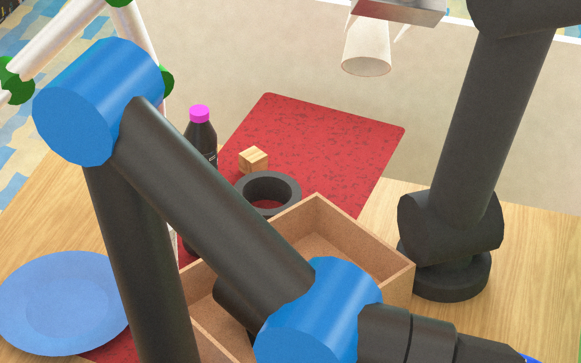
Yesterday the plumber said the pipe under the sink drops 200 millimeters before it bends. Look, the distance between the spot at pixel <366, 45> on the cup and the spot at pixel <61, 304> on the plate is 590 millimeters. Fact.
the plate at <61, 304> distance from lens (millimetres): 1397
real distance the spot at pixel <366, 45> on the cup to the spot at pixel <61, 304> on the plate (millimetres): 590
